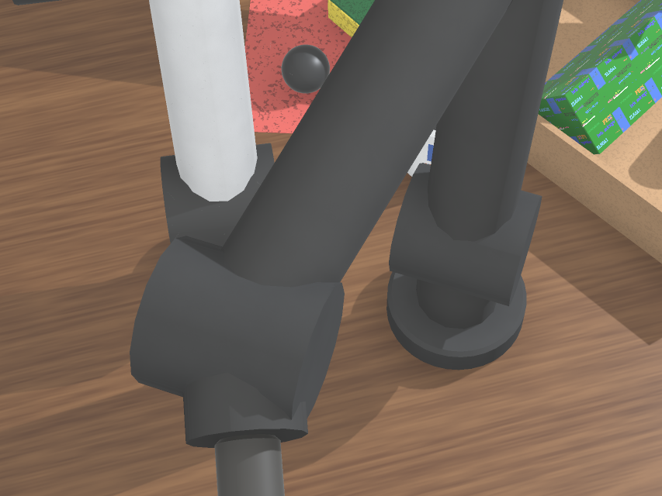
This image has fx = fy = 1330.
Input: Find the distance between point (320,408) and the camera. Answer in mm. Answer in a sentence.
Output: That's 1262 mm.
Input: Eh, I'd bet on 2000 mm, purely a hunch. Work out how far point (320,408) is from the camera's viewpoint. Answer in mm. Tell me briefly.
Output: 1262 mm from the camera.
